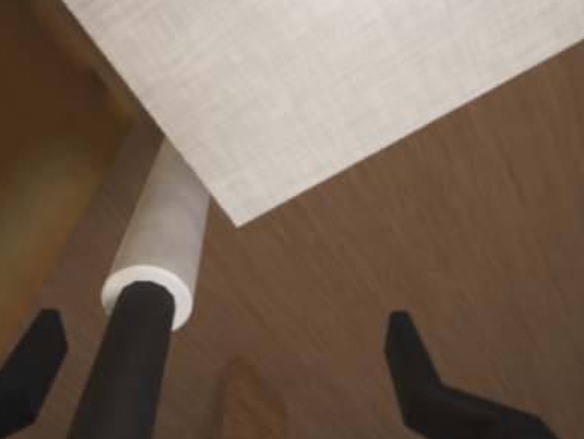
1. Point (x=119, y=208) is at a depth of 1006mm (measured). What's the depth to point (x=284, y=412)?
1306mm
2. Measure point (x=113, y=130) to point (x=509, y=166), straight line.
749mm
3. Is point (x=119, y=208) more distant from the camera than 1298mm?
no
